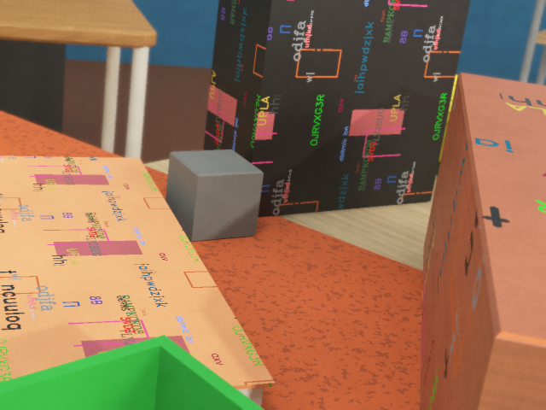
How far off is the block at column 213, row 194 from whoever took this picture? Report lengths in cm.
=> ~30.5 centimeters.
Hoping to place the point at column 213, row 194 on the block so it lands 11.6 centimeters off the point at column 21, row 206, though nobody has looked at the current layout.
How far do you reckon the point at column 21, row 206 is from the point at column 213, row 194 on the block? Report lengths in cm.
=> ~6.2 centimeters.
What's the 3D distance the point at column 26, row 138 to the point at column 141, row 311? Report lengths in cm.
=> ~18.3 centimeters.
